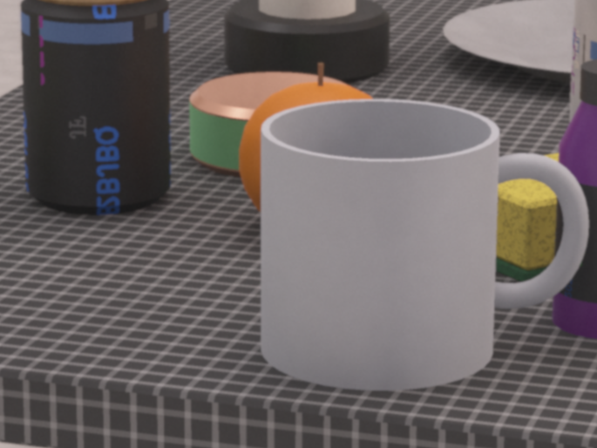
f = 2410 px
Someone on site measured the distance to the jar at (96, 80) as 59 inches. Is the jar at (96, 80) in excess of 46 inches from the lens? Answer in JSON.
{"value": true}
